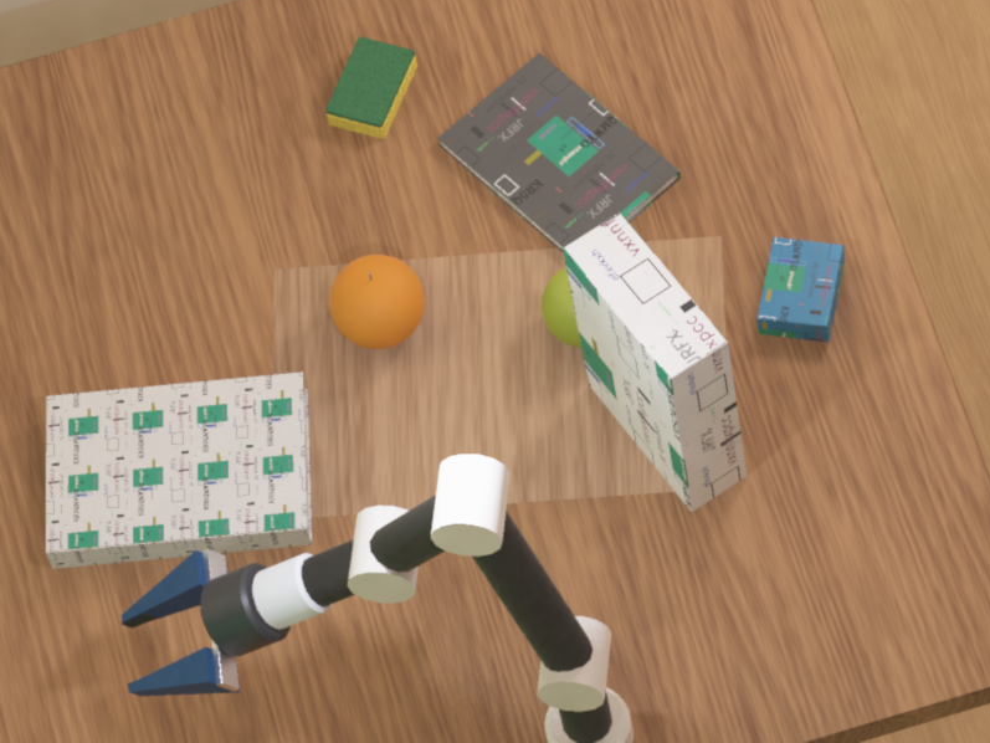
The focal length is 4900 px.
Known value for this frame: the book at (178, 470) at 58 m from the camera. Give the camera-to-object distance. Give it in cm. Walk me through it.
58 m can't be right, so I'll go by the picture.
True size: about 23.0 cm
Edge pixels: (46, 482), (308, 458)
Apparent size = sqrt((308 - 46)^2 + (482 - 458)^2) = 263 px
Distance = focal length * true size / apparent size = 4900 * 23.0 / 263 = 428.5 cm
